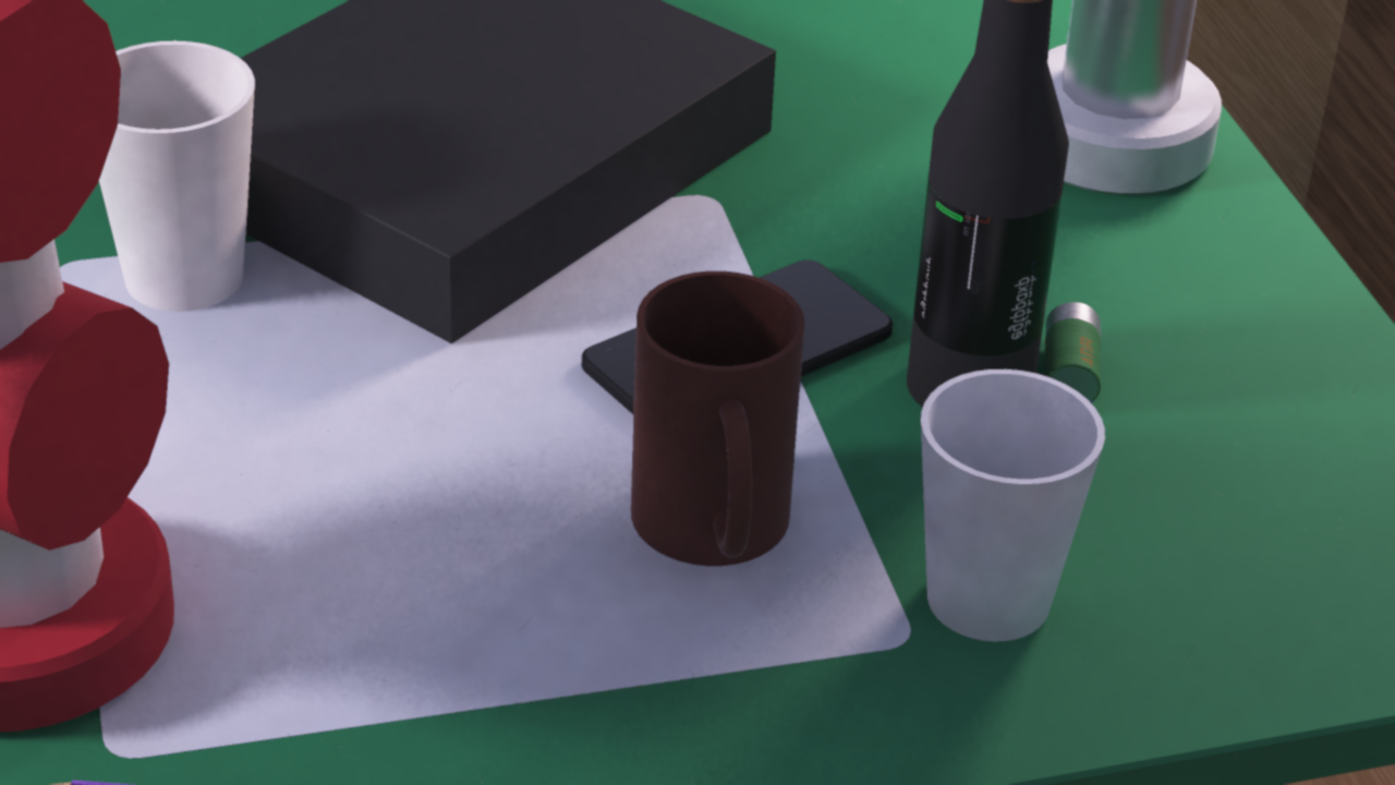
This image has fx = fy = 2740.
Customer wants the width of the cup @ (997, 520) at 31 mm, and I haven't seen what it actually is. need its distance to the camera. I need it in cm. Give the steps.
Physical size ~ 6.4 cm
Endpoints: (924, 505), (1082, 505)
Size in pixels = 1082 - 924 = 158 px
Distance = focal length * physical size / size in pixels = 2740 * 6.4 / 158 = 111.0 cm
